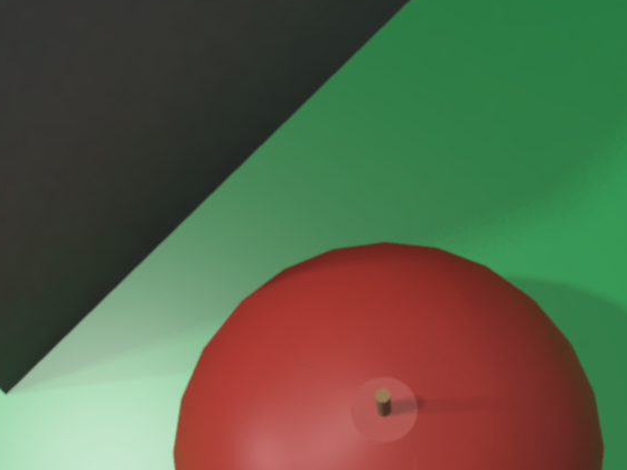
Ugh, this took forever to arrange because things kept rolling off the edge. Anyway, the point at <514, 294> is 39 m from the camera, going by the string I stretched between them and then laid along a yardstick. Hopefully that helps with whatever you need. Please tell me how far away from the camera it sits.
About 39 cm, going by the photo. Is 39 m a typo?

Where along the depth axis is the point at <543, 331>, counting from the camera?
38.6 cm.

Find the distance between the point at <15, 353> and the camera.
43.5 cm.

